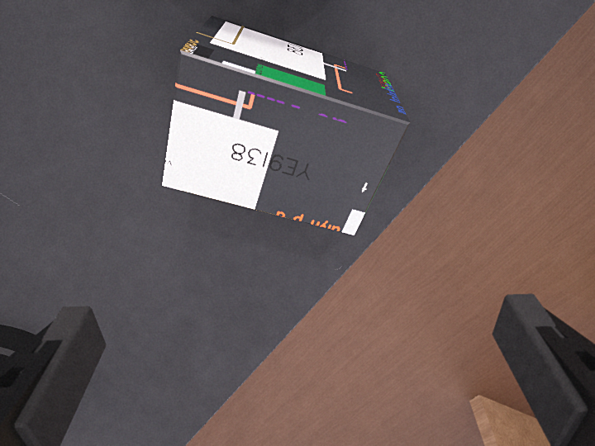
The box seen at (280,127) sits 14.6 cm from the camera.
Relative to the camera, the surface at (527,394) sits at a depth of 8.3 cm.
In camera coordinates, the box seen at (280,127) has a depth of 14.6 cm.
